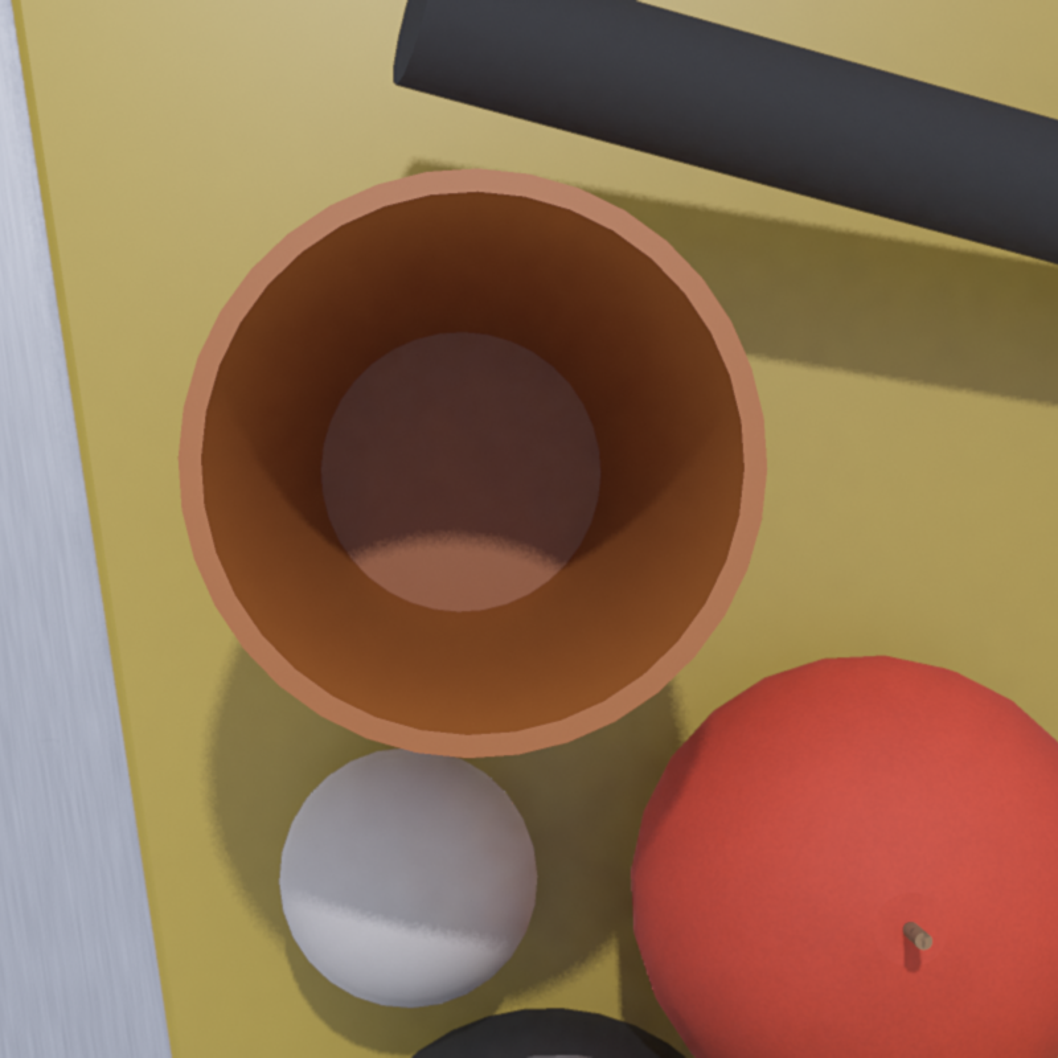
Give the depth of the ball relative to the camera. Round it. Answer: Depth: 42 cm.
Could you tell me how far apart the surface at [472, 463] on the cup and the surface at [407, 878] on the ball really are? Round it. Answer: Roughly 8 cm.
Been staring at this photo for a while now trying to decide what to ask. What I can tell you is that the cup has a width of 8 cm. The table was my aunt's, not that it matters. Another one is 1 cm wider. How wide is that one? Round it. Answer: That comes to 9 cm.
